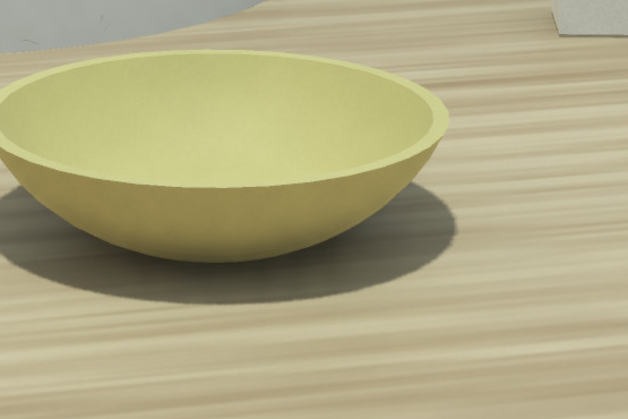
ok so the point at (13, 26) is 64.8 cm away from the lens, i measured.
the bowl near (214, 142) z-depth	56.3 cm
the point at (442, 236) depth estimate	53.3 cm
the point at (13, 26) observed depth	64.8 cm
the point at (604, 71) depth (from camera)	64 cm
